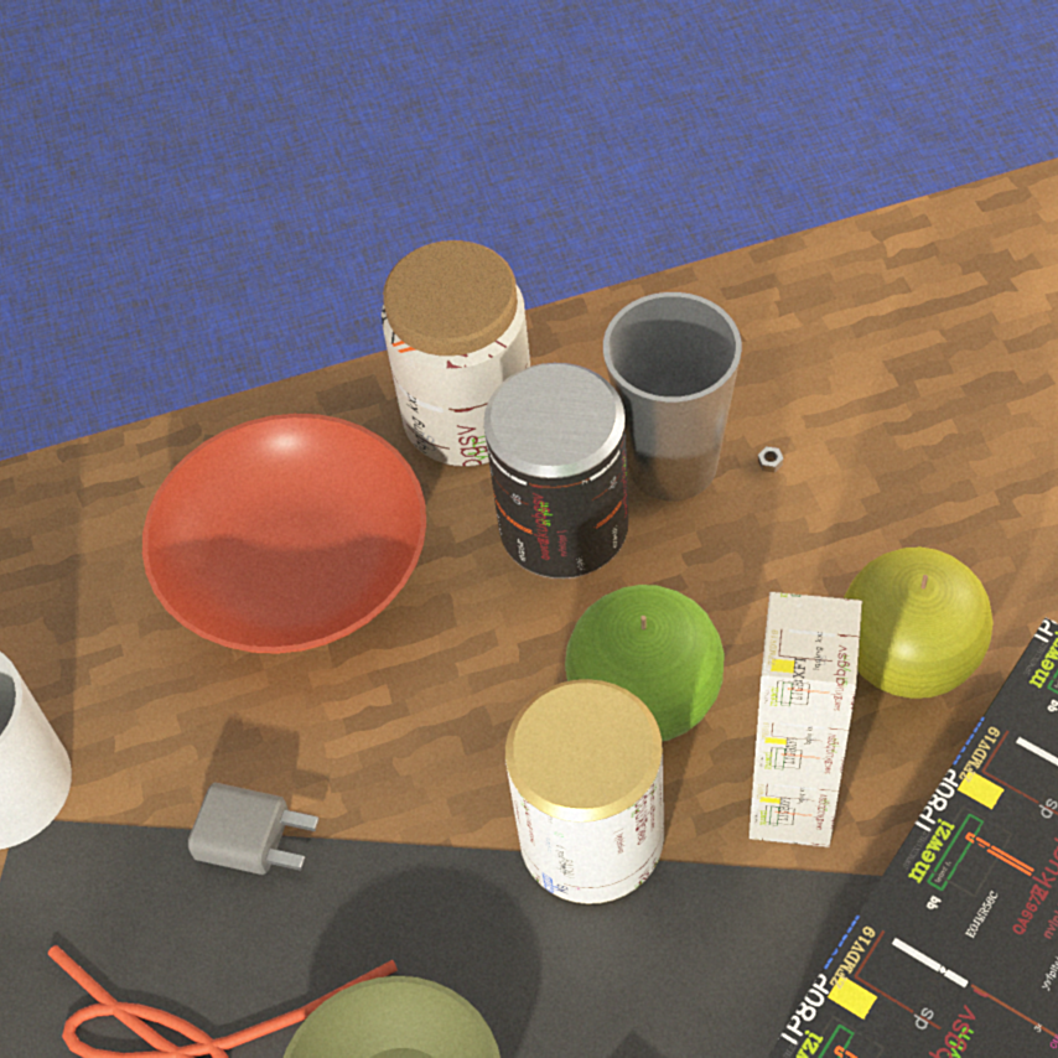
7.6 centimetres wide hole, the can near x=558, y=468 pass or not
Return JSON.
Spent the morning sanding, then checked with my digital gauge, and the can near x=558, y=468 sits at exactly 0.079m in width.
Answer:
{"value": false}
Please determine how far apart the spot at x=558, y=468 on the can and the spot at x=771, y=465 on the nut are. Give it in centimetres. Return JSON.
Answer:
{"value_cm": 18.7}
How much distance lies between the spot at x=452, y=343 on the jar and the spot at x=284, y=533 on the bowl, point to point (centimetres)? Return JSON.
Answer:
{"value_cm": 17.6}
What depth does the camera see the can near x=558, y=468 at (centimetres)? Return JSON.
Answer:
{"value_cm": 109.1}
